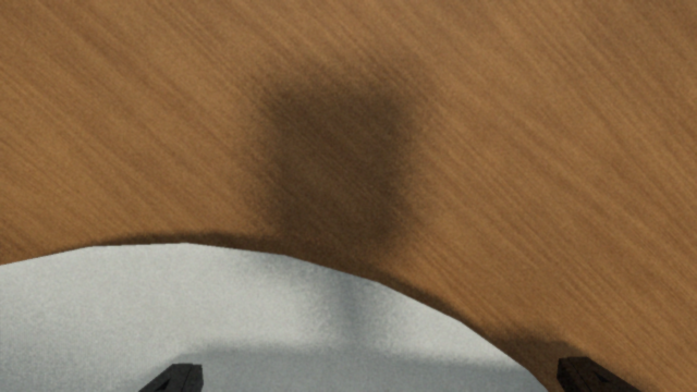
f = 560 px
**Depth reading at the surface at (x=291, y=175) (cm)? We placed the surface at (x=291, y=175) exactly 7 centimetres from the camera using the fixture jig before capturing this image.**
7 centimetres

